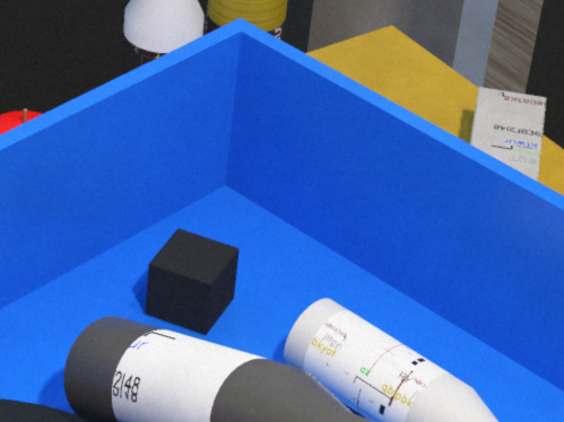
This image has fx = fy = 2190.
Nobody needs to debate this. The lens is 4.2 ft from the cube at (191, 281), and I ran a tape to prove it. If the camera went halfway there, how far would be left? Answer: 2.1 ft
